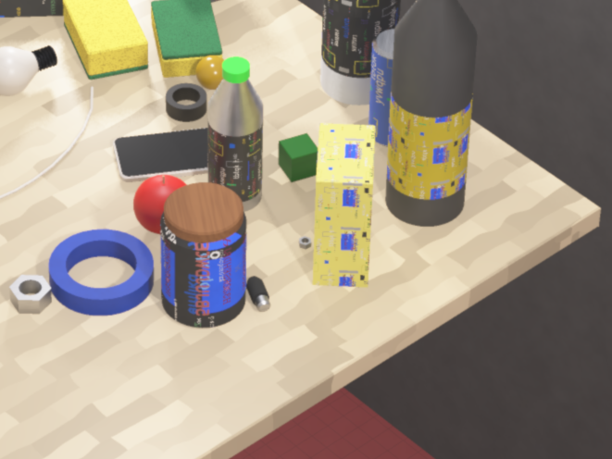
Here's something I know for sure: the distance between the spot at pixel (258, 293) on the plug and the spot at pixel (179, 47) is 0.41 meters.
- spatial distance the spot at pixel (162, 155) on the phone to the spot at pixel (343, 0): 0.27 meters
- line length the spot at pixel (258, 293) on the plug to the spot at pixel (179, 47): 0.41 meters
